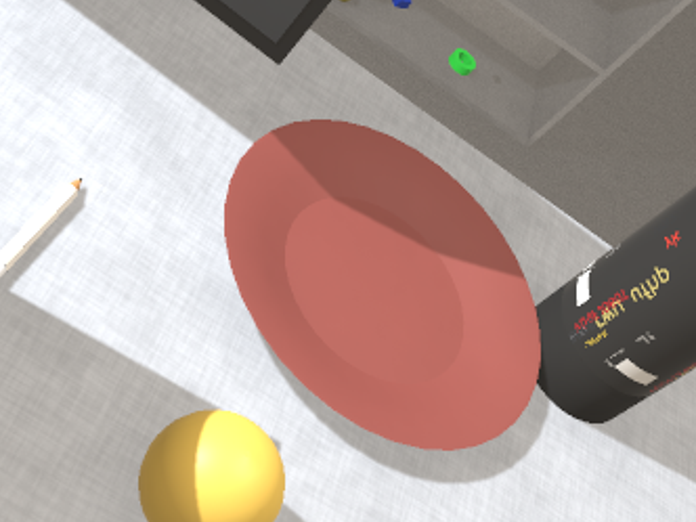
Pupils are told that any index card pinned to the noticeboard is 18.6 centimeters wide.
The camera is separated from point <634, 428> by 79.5 centimeters.
